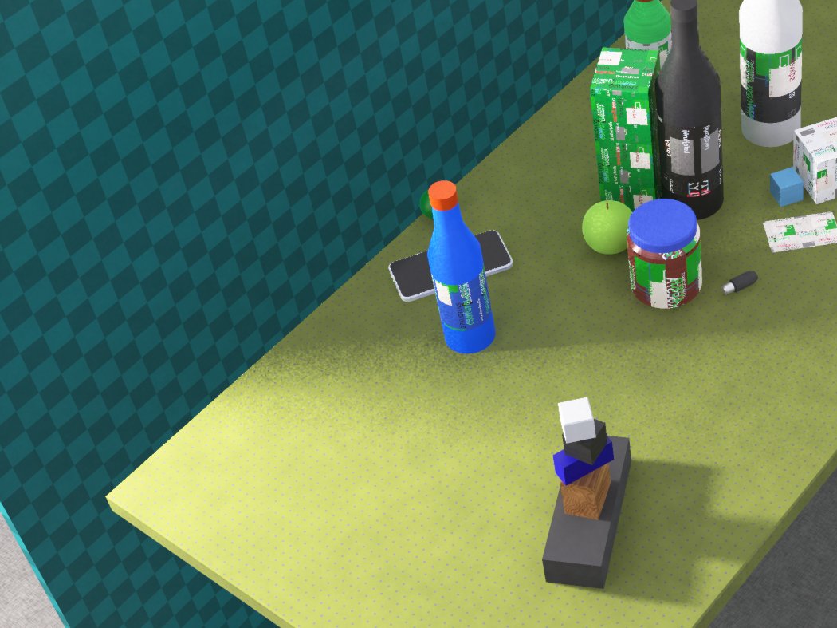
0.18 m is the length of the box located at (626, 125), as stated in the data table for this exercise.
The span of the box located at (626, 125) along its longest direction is 0.18 m.
